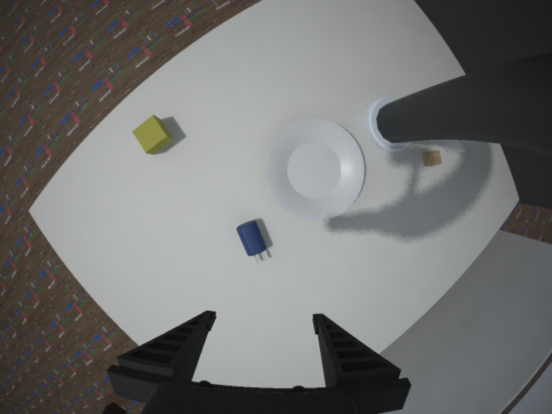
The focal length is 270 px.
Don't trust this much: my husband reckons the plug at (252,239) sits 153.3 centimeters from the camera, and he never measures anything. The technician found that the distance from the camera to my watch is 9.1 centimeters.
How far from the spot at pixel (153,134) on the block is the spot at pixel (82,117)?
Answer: around 105.6 centimeters
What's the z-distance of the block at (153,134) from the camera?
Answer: around 33.2 centimeters
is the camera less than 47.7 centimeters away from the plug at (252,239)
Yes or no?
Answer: yes
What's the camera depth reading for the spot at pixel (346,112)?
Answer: around 40 centimeters
